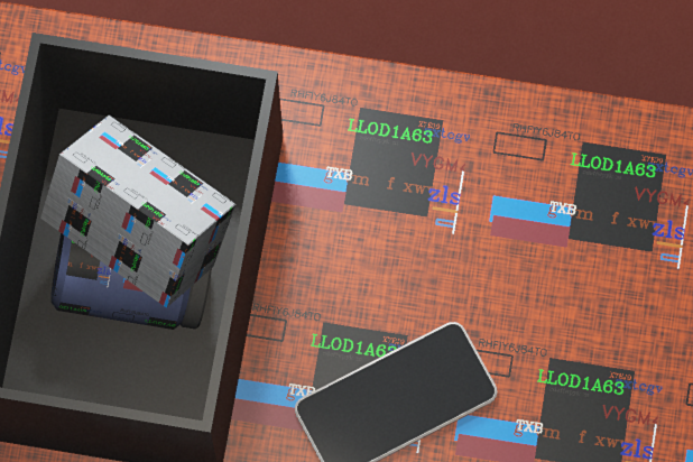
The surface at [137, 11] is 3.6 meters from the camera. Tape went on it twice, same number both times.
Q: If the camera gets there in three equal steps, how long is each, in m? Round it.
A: 1.2 meters.
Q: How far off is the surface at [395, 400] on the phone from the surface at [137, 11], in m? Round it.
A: 0.9 meters.
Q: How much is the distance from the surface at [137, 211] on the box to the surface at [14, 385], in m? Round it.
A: 0.2 meters.
